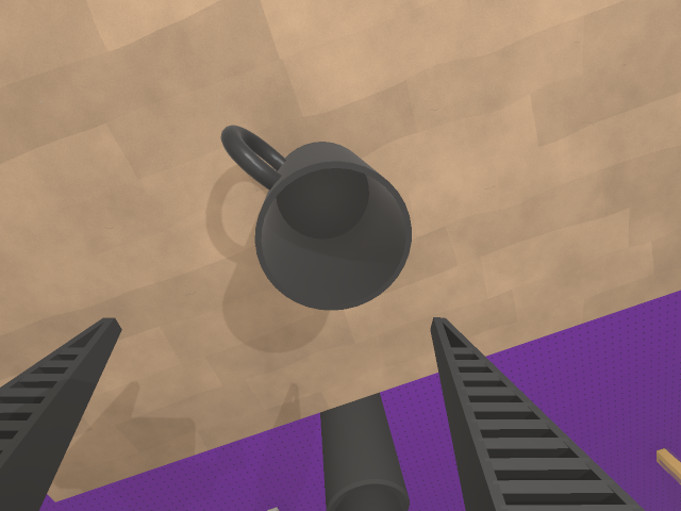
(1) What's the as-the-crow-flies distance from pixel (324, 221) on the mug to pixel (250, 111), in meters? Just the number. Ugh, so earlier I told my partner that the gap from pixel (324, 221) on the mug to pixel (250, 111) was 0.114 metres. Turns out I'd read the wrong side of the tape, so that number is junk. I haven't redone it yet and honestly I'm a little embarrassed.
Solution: 0.093
